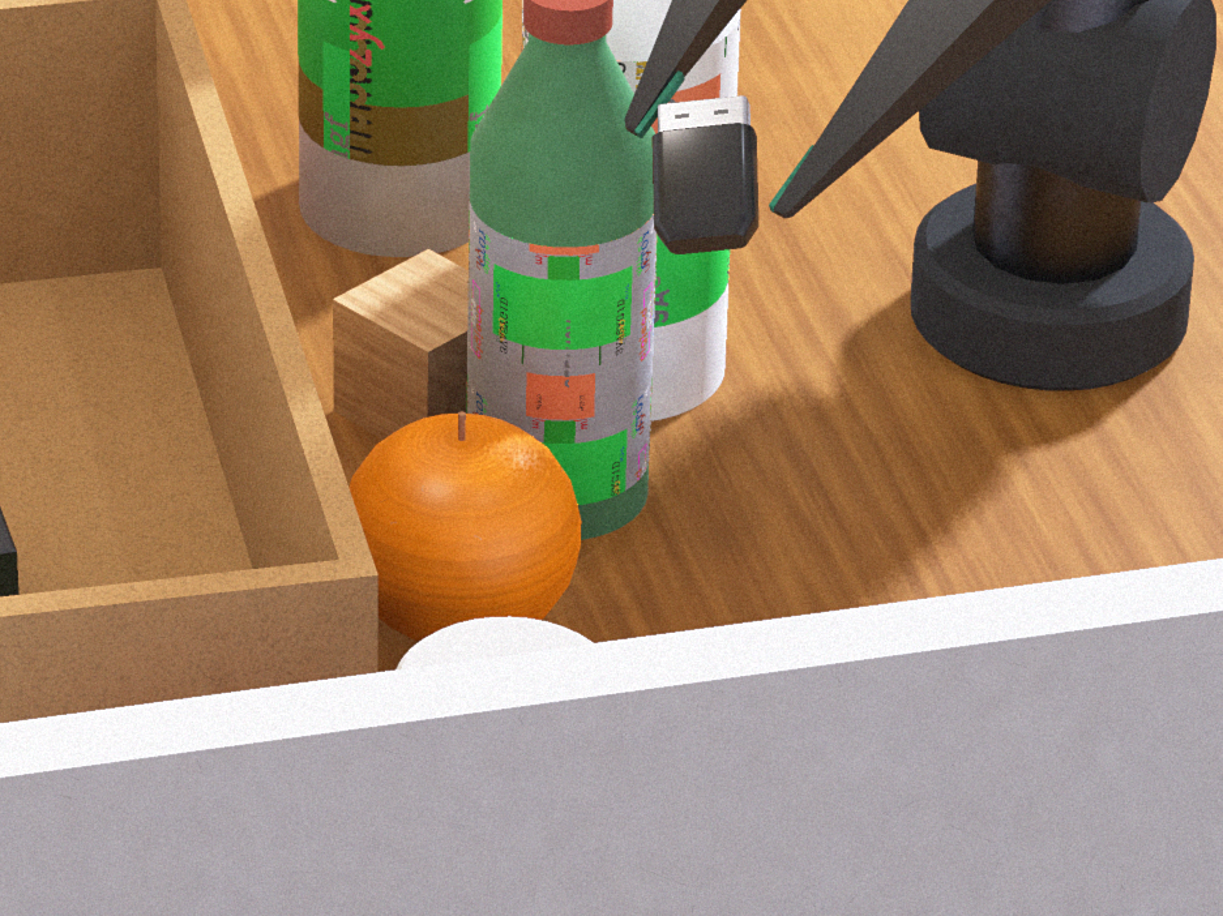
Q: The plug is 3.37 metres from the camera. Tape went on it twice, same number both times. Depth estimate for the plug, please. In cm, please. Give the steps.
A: Depth ≈ 337.0 cm (your figure)
Answer: 337.0 cm
